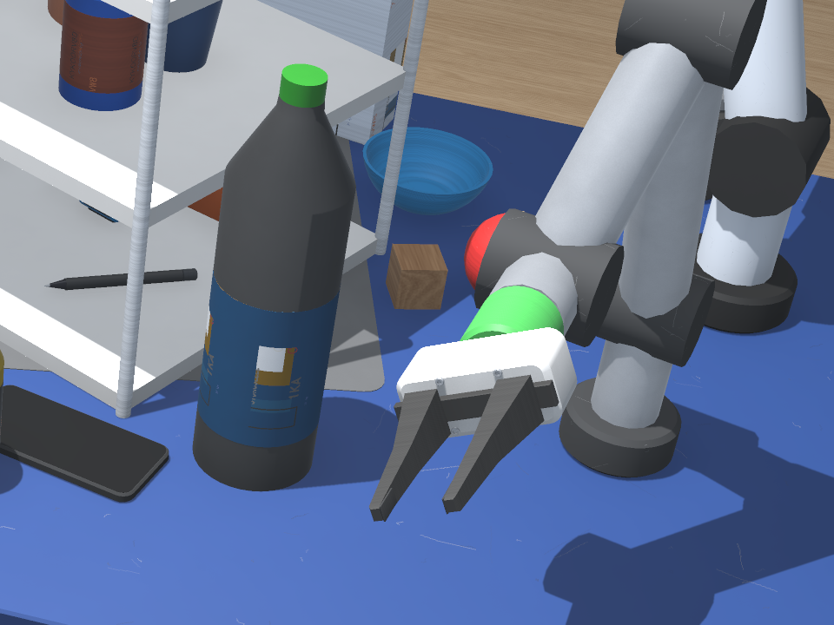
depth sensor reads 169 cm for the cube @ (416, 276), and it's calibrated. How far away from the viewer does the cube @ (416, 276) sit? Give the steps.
Distance = 169.0 cm, as given
So the depth is 169.0 cm.
